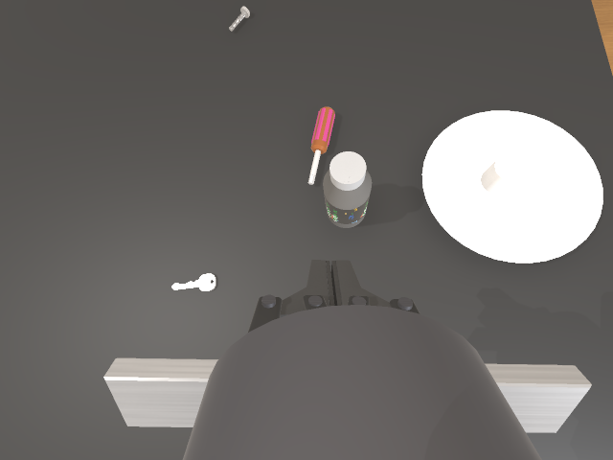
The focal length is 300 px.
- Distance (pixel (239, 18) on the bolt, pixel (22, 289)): 45.7 cm
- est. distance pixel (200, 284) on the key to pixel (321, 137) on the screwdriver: 21.7 cm
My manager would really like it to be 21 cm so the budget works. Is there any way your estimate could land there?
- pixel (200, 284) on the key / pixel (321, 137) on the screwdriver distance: 21.7 cm
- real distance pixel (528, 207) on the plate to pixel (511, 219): 2.3 cm
